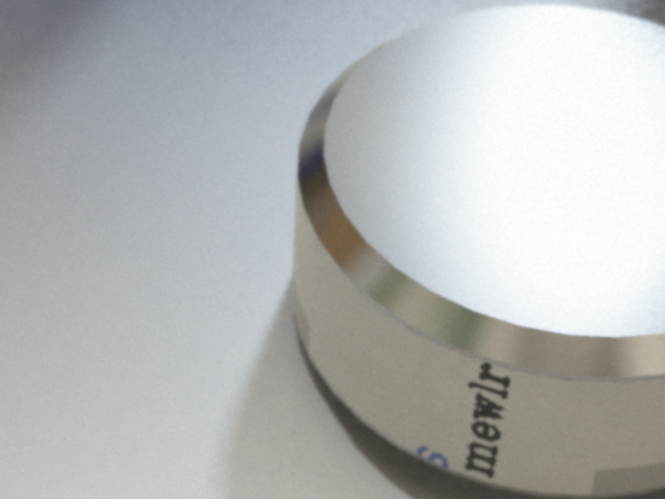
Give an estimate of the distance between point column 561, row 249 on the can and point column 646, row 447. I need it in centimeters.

around 3.1 cm

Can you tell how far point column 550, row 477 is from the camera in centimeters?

around 25.5 cm

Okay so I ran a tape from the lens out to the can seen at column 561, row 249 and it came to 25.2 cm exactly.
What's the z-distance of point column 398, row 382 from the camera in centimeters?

around 25.5 cm

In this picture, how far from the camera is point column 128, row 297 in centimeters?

around 28.9 cm

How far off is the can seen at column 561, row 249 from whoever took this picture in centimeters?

25.2 cm

